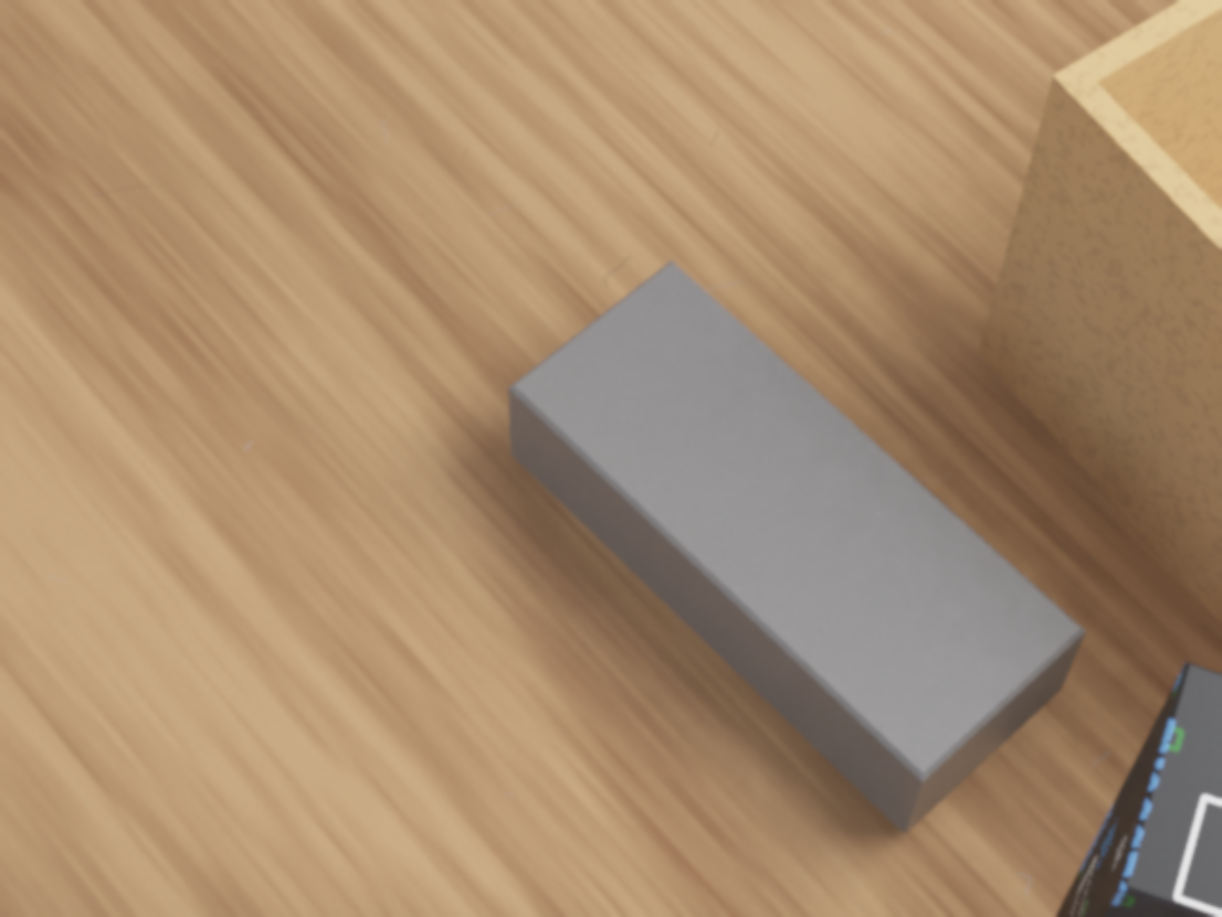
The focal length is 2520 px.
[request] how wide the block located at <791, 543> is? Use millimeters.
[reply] 64 millimetres
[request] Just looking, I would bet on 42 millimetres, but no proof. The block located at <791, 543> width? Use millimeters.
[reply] 64 millimetres
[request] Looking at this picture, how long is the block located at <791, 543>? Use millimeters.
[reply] 145 millimetres
